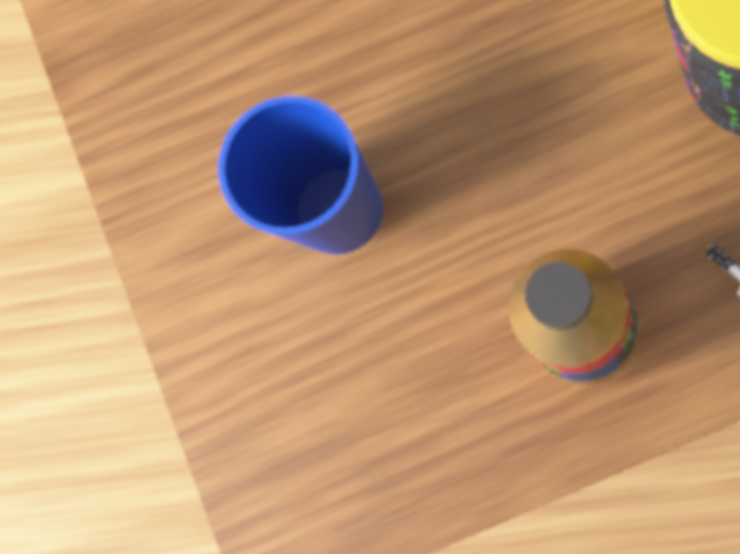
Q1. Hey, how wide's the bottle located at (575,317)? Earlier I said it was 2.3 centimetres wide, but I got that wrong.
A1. 5.3 centimetres.

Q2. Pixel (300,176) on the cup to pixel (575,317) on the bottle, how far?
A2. 20.4 centimetres.

